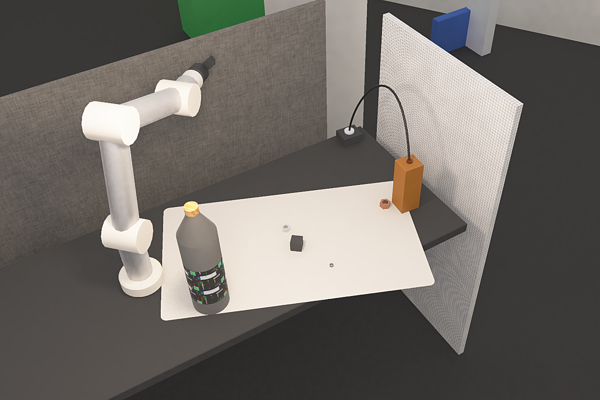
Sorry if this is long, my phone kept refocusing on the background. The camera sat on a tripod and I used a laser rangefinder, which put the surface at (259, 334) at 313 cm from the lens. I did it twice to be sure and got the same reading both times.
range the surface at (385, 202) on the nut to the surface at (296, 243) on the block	40 cm
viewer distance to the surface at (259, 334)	313 cm
